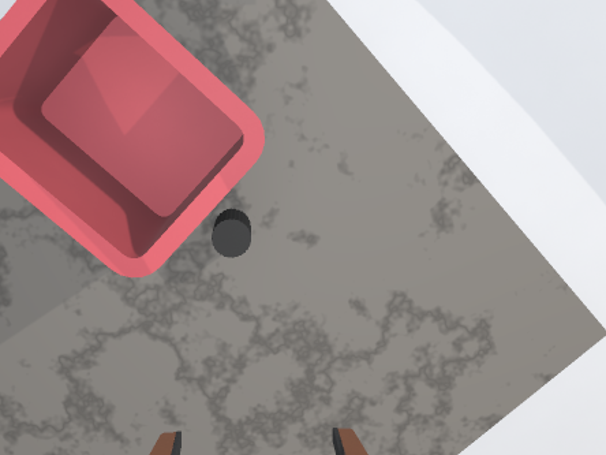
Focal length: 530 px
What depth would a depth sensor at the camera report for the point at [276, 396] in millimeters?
approx. 294 millimetres

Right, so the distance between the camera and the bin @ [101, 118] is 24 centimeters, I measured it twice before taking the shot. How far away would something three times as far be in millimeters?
720 millimetres

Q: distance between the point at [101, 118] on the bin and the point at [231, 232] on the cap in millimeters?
approx. 81 millimetres

